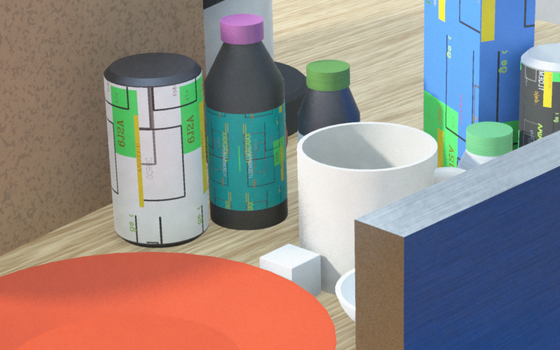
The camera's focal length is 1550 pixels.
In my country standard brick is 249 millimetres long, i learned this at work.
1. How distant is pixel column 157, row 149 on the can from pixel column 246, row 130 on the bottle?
66 millimetres.
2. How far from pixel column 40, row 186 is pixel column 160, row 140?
103 millimetres.
